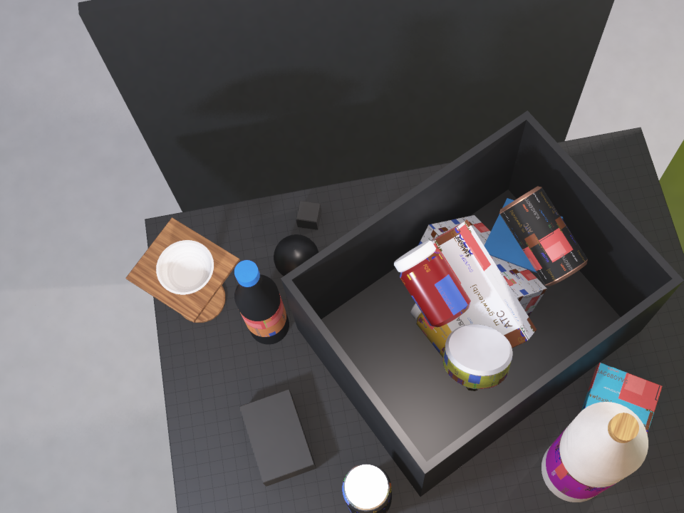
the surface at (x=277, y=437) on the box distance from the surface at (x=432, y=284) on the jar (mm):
319
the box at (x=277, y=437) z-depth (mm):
1294
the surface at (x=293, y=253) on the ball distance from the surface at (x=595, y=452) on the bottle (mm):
523
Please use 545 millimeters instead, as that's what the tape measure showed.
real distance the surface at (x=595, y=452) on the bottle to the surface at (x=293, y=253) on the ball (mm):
545
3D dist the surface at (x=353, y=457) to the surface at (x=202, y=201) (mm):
823
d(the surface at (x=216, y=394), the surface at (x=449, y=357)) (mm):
392
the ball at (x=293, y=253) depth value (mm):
1419
